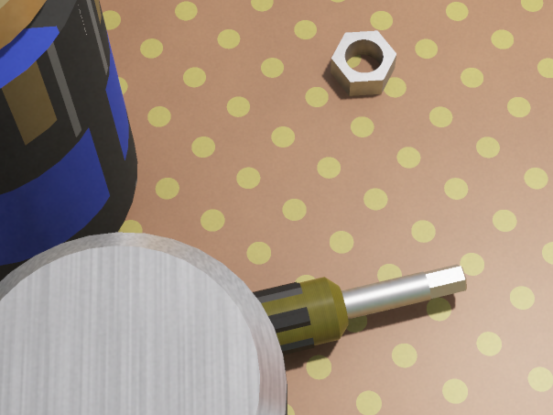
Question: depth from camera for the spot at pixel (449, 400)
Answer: 33.3 centimetres

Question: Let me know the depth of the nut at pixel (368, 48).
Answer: 37 centimetres

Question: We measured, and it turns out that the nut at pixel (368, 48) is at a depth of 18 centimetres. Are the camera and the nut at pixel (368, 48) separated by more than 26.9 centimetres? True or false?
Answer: False

